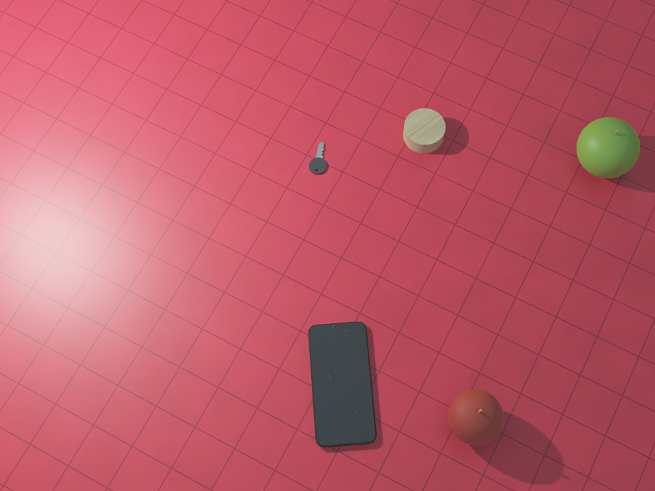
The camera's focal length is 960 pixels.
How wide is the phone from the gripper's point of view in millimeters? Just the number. 70
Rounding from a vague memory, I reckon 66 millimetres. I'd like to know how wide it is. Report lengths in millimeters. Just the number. 70
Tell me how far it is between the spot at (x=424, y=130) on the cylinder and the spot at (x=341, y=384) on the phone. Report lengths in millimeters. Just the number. 346
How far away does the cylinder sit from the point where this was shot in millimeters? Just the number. 1228
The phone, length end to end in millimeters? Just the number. 145
